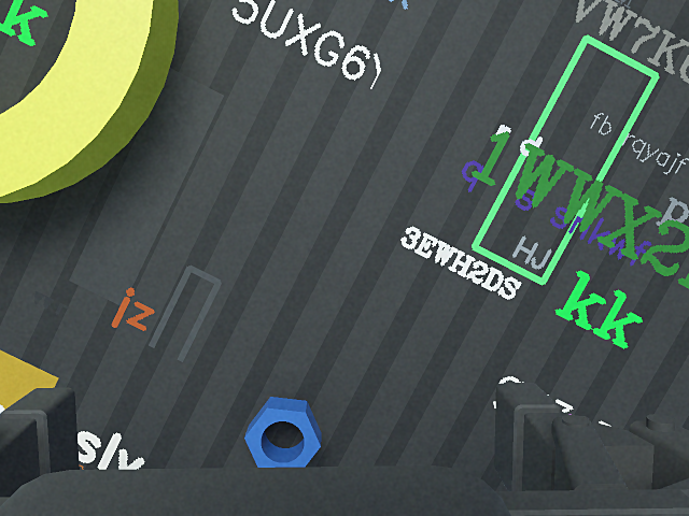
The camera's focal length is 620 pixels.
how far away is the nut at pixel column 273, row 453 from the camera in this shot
Roughly 7.3 in.

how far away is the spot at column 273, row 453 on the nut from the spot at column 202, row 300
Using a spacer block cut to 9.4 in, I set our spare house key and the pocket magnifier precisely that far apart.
Roughly 2 in.

